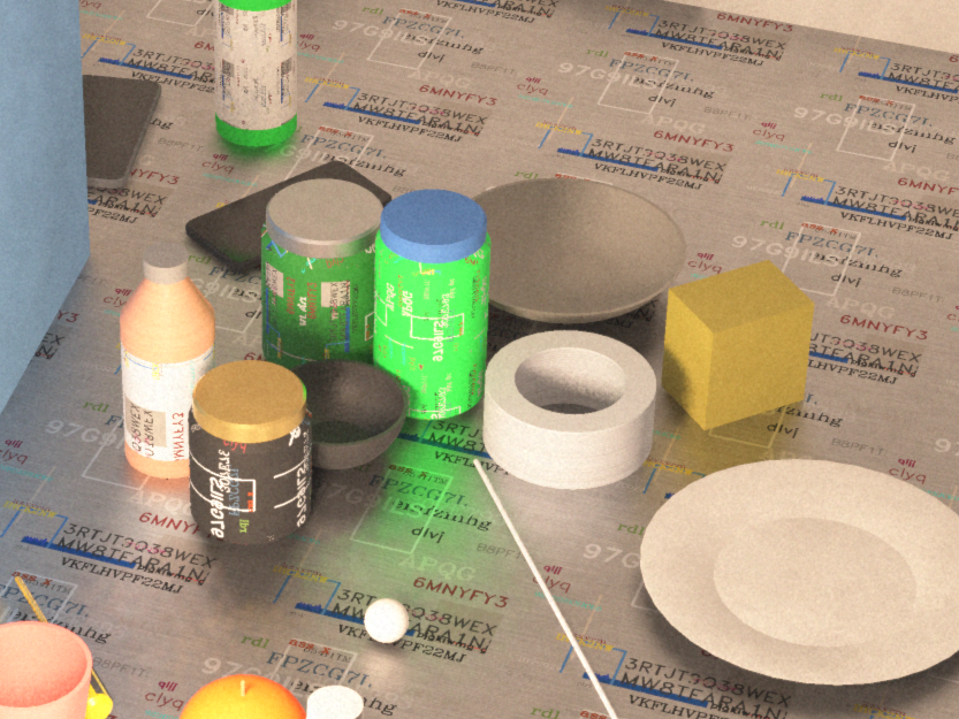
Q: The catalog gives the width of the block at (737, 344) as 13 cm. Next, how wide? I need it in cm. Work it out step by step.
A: Physical span ≈ 13.0 cm (given)
So the width is 13.0 cm.
